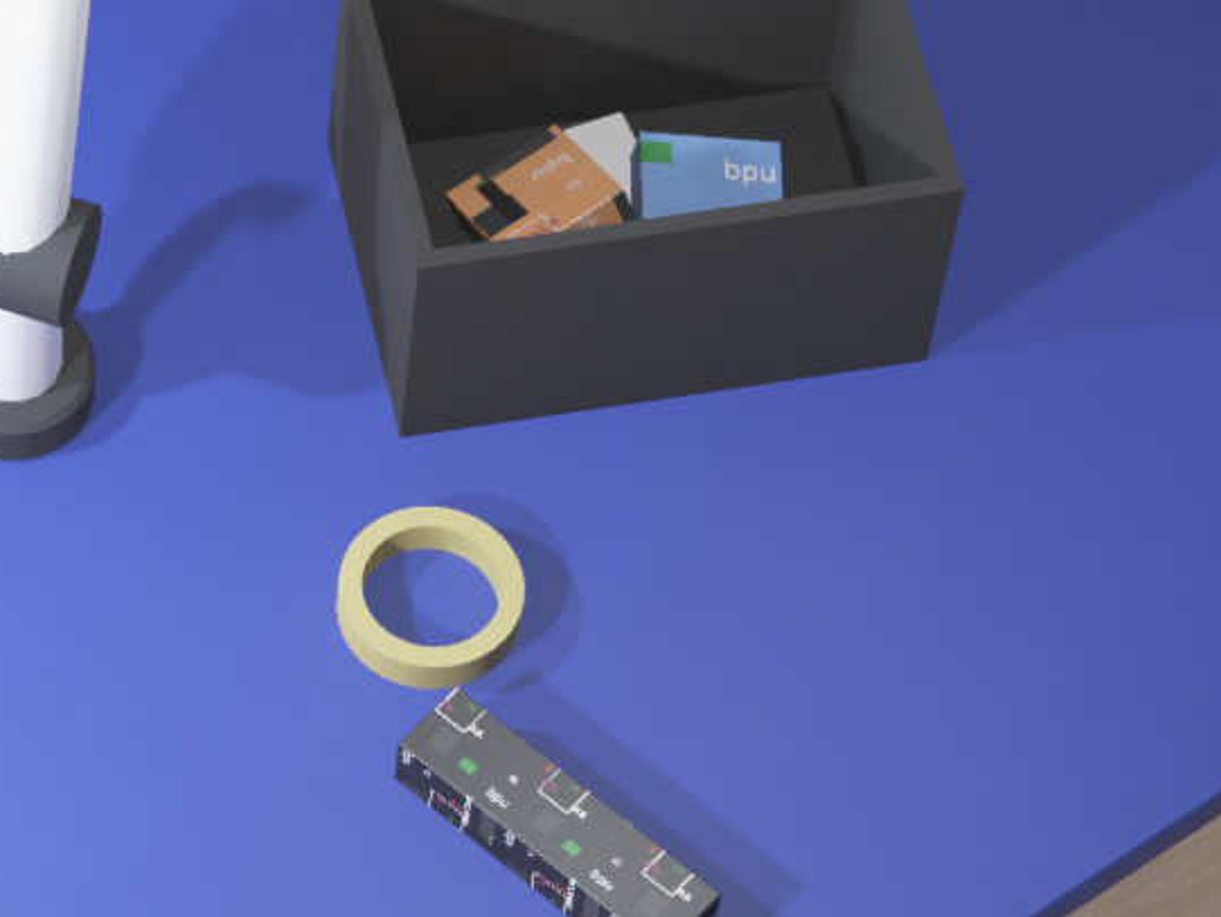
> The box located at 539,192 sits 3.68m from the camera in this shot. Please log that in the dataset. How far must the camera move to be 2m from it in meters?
1.68m
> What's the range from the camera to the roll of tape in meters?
3.62m
